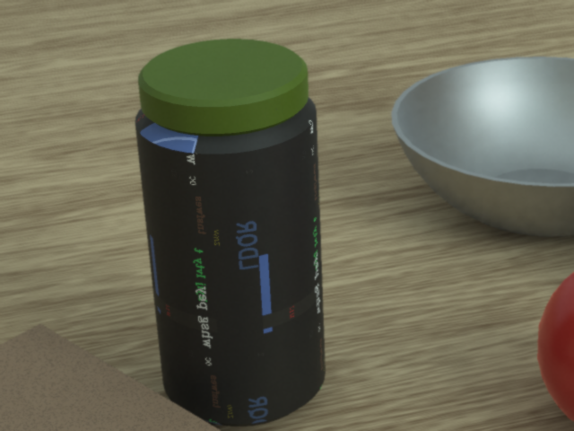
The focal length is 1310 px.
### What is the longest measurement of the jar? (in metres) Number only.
0.162

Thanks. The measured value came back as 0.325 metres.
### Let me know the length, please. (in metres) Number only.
0.325

